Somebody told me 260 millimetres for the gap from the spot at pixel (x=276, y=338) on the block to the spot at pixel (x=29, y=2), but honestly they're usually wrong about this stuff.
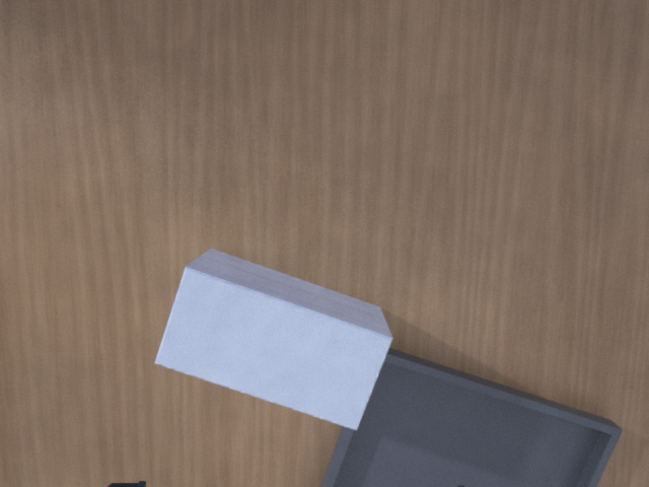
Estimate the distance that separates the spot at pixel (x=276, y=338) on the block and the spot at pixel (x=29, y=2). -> 236 millimetres
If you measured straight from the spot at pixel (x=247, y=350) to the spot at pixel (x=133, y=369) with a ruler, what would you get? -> 107 millimetres
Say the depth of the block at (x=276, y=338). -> 249 millimetres
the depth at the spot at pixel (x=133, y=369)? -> 313 millimetres
